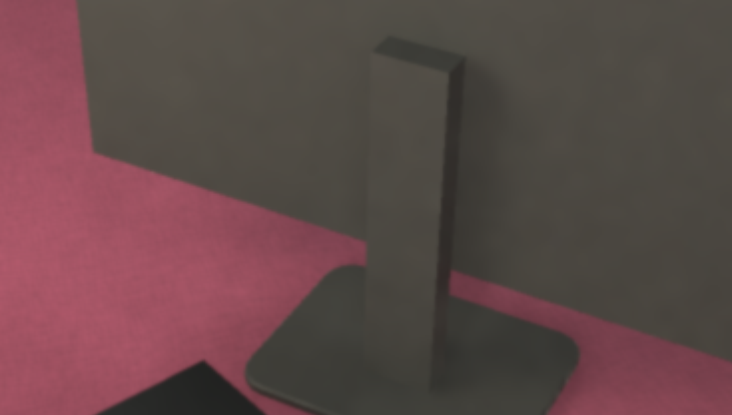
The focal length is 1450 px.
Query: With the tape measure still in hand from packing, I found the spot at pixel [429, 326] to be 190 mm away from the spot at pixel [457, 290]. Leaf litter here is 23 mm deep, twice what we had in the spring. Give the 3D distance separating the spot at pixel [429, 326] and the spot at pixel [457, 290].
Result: 190 mm
